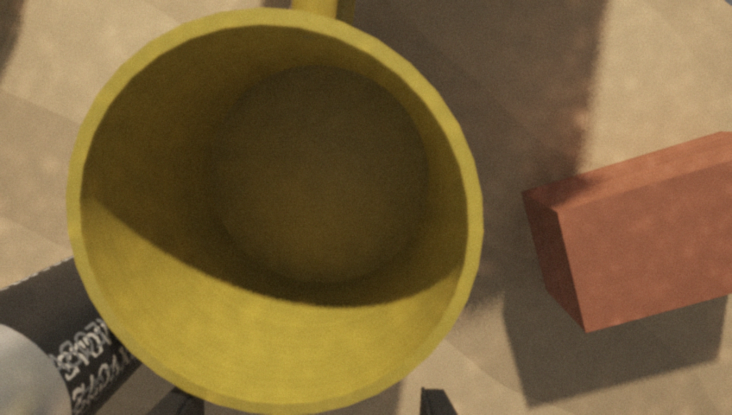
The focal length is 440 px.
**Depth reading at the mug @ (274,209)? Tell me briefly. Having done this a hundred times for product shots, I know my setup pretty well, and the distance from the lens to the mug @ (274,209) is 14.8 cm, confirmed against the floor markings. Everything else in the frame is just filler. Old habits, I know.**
From what you told me, 14.8 cm.

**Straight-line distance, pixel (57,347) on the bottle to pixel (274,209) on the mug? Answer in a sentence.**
It comes to 7.2 cm.

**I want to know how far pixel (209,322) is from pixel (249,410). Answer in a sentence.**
It comes to 2.7 cm.

